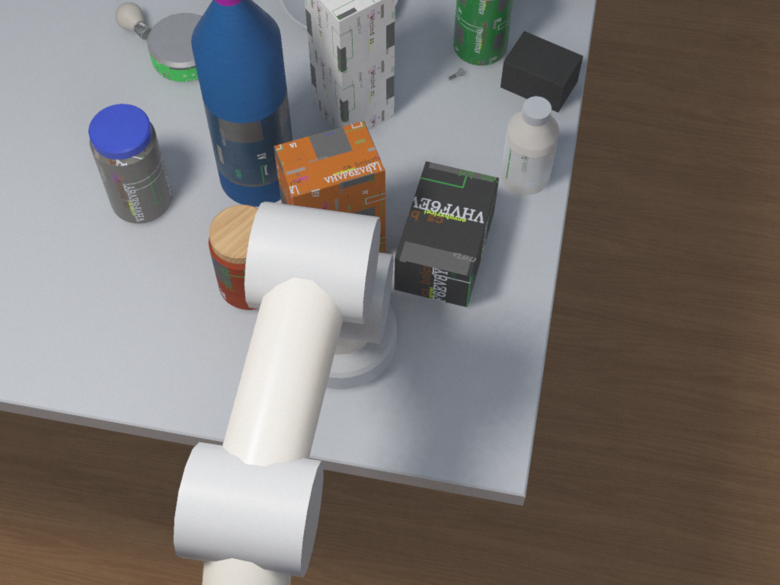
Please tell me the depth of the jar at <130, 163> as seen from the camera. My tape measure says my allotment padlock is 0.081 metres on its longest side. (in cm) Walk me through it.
Actual size ≈ 6.8 cm
Opposite edges: (99, 173), (161, 153)
Size in the image = sqrt((161 - 99)^2 + (173 - 153)^2) = 65 px
Focal length ≈ 1210 px
Depth = focal length * actual size / size in the image = 1210 * 6.8 / 65 = 126.6 cm
